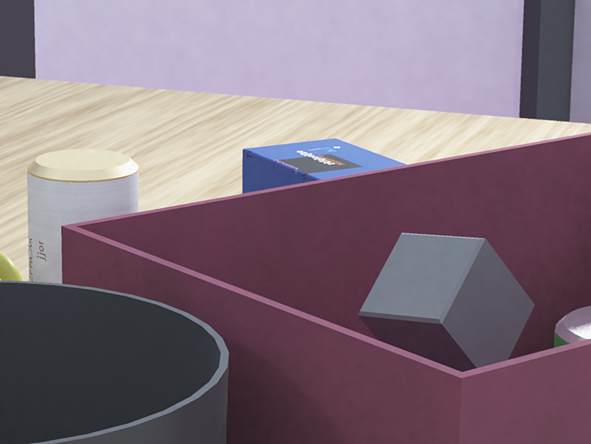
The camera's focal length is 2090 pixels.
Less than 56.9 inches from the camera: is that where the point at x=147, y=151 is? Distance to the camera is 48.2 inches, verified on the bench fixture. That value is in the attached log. Yep.
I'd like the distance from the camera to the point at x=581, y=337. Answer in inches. 31.3 inches.
